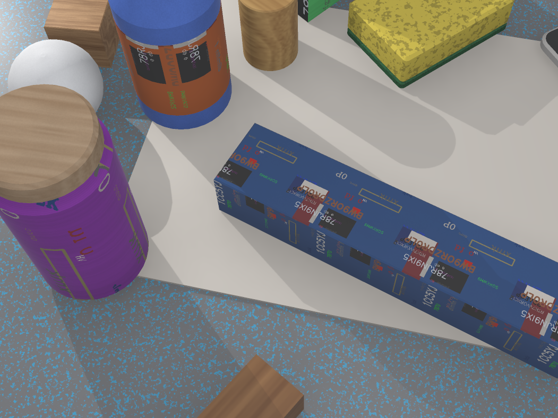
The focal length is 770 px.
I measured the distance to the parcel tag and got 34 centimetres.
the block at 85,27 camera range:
49.7 centimetres
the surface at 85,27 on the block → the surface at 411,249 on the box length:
25.4 centimetres
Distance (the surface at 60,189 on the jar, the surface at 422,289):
19.2 centimetres
